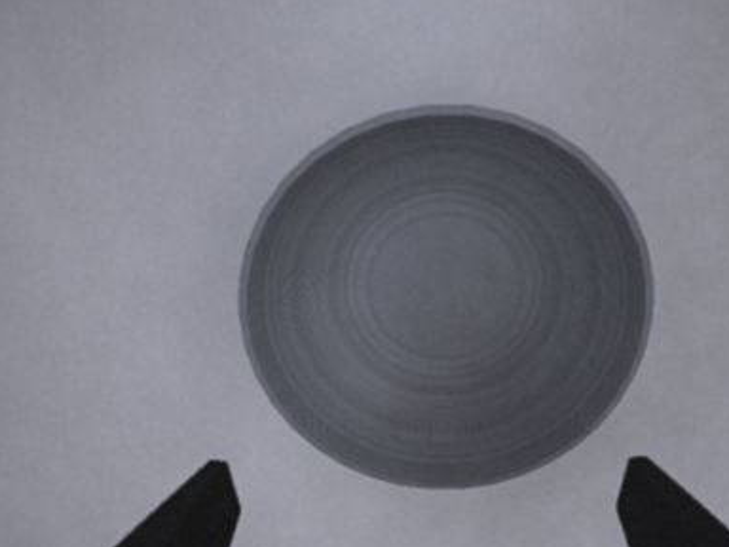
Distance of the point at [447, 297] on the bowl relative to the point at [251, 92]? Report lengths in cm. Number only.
11
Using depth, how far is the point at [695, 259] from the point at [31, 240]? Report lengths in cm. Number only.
31
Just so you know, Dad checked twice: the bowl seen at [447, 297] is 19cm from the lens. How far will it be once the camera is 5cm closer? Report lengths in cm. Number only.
14
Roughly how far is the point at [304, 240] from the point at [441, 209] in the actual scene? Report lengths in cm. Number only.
5
